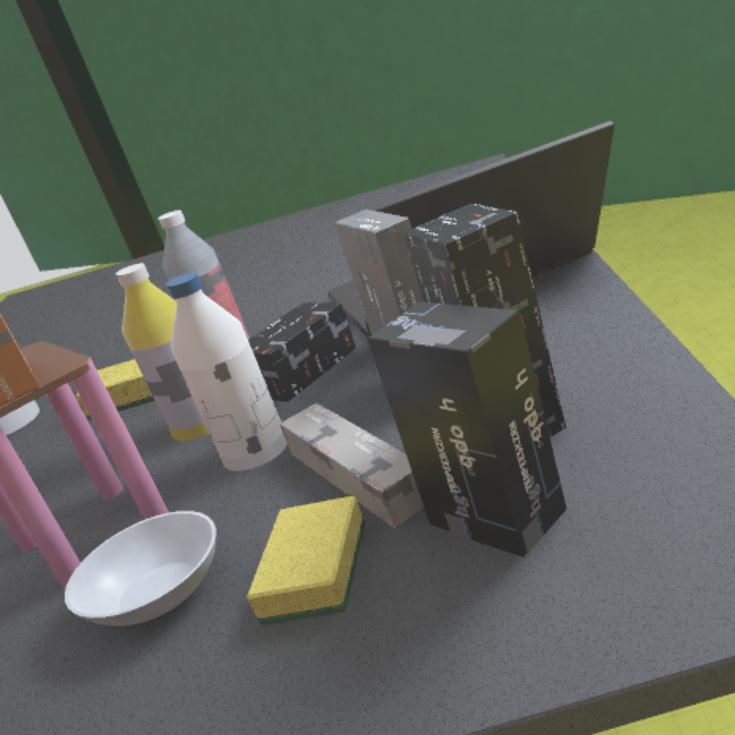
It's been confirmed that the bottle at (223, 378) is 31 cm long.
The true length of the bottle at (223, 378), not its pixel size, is 31 cm.
